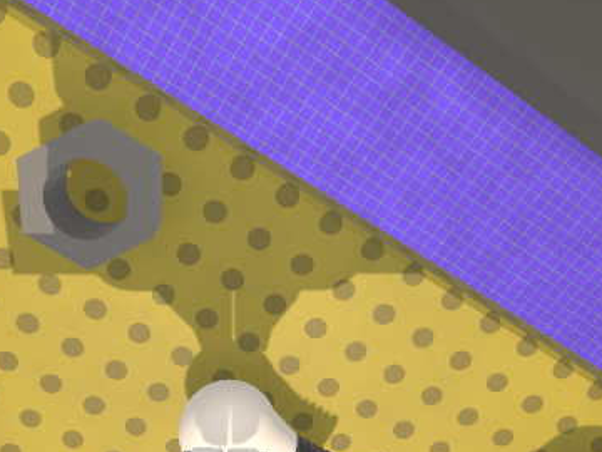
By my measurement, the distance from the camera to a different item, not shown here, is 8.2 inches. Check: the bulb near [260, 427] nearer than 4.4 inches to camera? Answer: No.
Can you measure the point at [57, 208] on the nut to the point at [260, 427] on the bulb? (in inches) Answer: 3.1 inches.
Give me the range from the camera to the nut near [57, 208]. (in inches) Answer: 5.5 inches.
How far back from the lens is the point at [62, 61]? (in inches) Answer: 5.5 inches.
